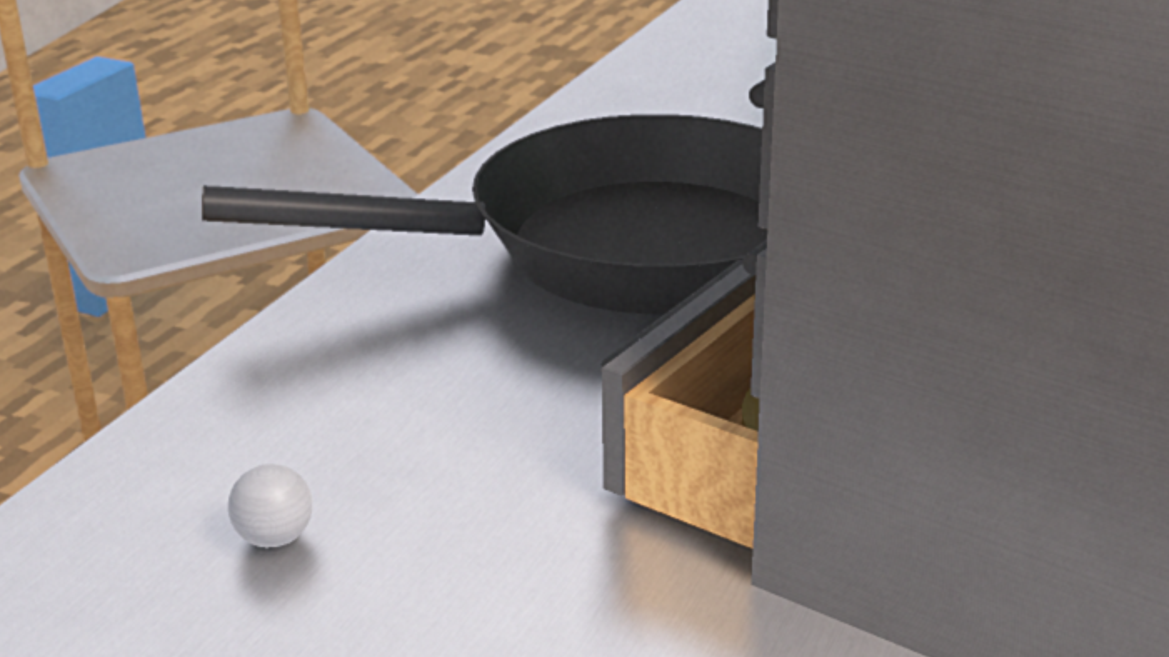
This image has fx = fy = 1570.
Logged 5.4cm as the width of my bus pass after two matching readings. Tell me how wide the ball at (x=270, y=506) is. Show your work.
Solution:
Depth: about 73.9 cm
Endpoints: (232, 524), (307, 487)
Apparent size = sqrt((307 - 232)^2 + (524 - 487)^2) = 84 px
Actual size = depth * apparent size / focal length = 73.9 * 84 / 1570 = 4.0 cm
